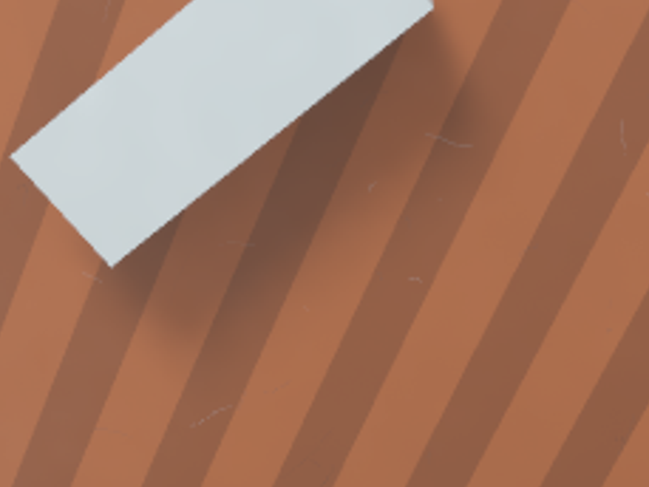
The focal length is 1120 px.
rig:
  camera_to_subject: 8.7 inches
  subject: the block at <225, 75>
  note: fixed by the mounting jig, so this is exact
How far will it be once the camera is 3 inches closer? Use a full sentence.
It works out to 5.7 inches.
